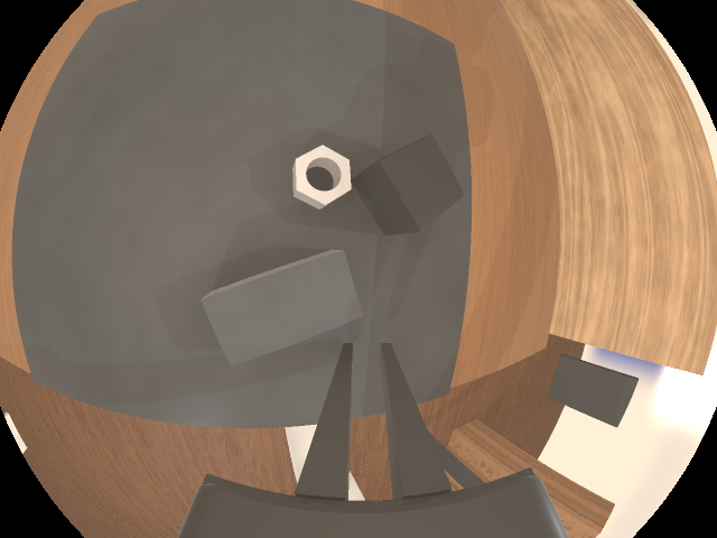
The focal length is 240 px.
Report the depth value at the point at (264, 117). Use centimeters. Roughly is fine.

13 cm

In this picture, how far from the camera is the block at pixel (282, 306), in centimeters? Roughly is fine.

12 cm

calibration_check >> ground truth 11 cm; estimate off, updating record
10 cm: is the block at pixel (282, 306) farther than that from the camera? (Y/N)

Y

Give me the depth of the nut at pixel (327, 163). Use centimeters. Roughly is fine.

13 cm

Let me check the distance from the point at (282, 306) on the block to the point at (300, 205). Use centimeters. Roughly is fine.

6 cm

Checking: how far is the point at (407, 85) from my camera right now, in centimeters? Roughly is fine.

15 cm

